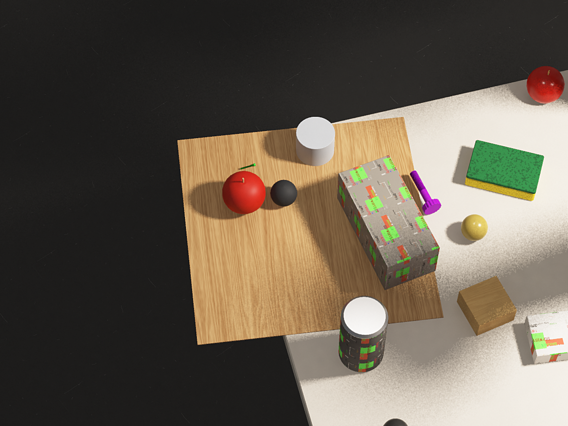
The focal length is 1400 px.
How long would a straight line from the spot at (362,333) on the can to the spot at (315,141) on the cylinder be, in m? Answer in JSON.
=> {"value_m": 0.38}
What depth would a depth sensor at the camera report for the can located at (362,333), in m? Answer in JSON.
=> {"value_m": 1.93}
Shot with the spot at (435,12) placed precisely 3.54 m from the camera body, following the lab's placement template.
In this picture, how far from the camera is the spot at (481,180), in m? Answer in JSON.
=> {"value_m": 2.17}
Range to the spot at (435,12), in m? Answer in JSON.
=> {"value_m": 3.54}
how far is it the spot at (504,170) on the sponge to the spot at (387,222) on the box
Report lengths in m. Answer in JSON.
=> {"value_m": 0.23}
